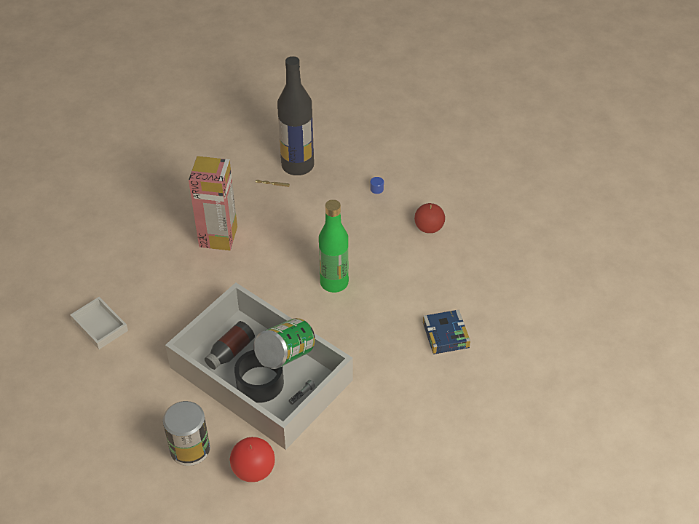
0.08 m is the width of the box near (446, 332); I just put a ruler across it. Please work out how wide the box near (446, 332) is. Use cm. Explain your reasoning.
Real span ≈ 8.0 cm (given)
There's nothing to calculate: the width is 8.0 cm.
